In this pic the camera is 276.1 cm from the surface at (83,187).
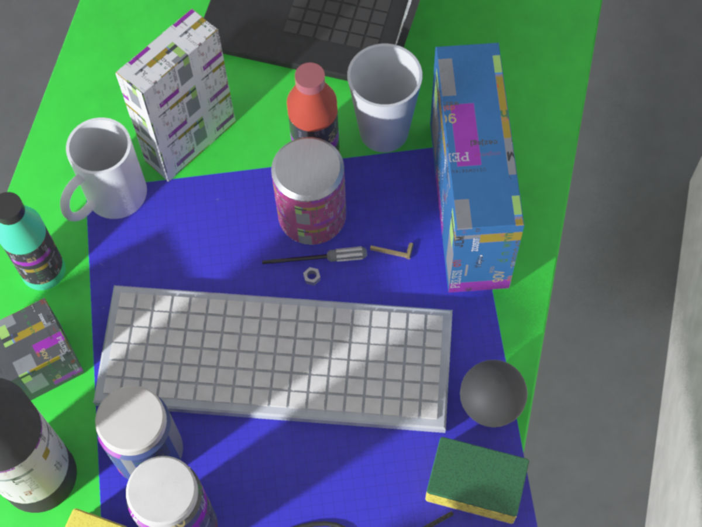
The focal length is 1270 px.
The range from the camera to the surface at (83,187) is 276.1 cm.
